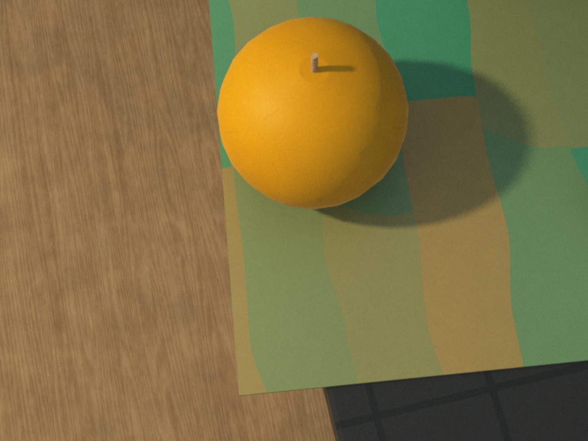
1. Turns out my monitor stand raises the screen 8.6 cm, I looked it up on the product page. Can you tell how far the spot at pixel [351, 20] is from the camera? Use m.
It's 0.39 m away.
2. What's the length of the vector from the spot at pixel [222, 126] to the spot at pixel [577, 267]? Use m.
Somewhere around 0.162 m.
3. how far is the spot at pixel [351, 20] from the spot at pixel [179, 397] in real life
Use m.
Close to 0.926 m.
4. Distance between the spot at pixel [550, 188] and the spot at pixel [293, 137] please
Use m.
Approximately 0.13 m.
